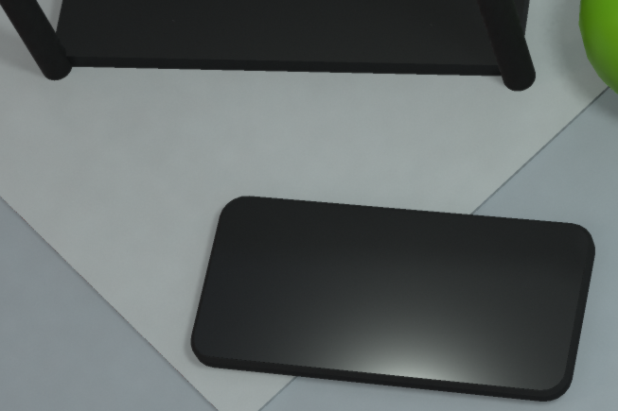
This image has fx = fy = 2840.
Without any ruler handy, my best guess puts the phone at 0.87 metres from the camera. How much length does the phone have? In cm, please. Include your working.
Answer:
Depth: about 113.4 cm
Opposite edges: (206, 276), (583, 315)
Span in the image = sqrt((583 - 206)^2 + (315 - 276)^2) = 379 px
Physical span = depth * span in the image / focal length = 113.4 * 379 / 2840 = 15.1 cm
